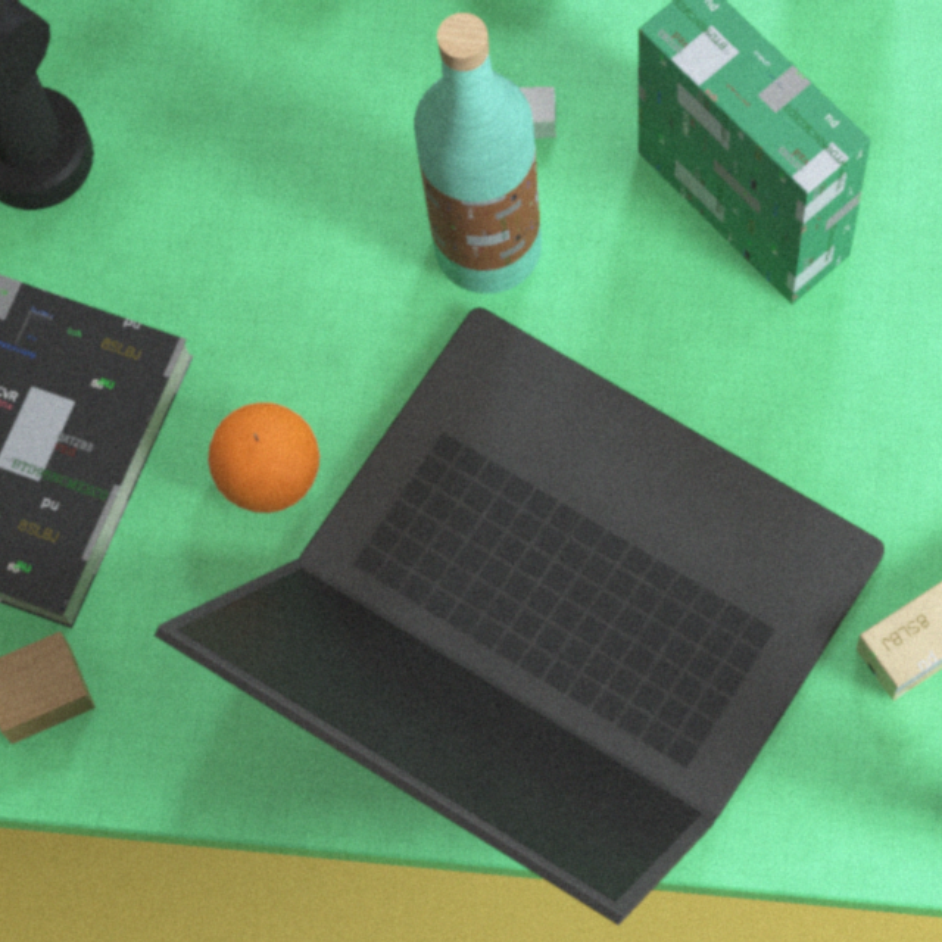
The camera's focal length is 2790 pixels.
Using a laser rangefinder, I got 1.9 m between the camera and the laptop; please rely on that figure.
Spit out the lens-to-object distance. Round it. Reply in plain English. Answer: The answer is 1.9 m.
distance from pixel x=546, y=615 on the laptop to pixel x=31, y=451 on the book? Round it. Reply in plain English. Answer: 0.4 m
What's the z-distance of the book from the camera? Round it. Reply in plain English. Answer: It's 1.9 m away.
